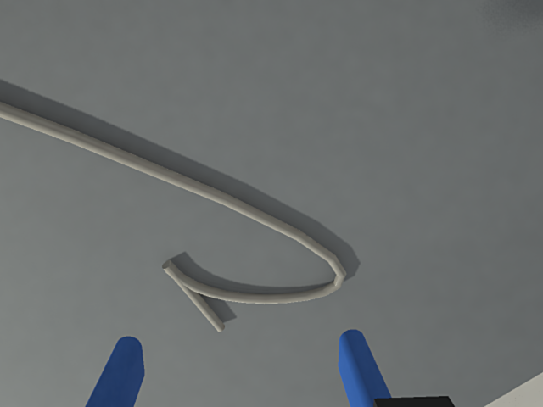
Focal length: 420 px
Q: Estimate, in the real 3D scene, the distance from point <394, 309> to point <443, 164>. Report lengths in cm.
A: I'd say 10.4cm.
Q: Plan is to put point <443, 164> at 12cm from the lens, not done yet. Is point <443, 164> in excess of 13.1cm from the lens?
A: Yes.
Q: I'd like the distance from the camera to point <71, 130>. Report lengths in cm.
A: Approximately 15.8cm.
